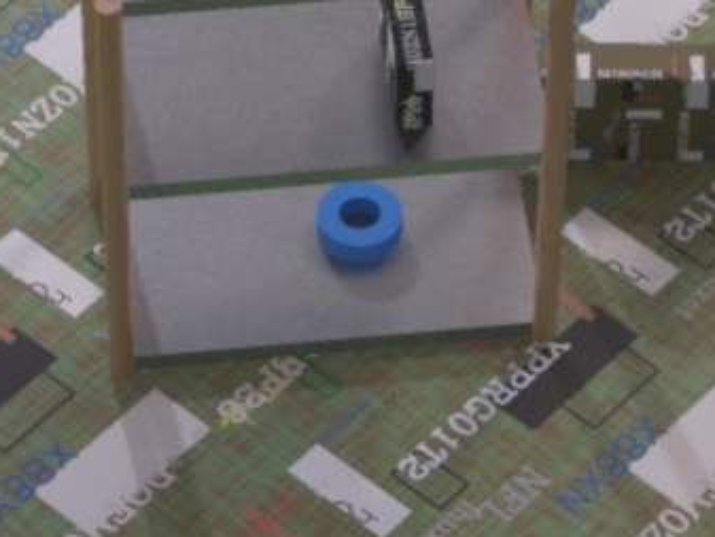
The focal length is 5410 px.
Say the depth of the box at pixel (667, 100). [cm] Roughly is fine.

411 cm

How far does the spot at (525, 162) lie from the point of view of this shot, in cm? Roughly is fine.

390 cm

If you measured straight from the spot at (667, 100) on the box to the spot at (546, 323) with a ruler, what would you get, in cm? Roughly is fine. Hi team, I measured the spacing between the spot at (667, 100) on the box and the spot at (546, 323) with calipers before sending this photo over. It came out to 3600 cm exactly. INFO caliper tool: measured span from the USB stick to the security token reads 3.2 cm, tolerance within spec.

Roughly 21 cm. The 3600 cm figure must have the wrong number or unit.

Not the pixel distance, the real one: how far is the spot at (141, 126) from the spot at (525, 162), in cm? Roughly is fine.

28 cm

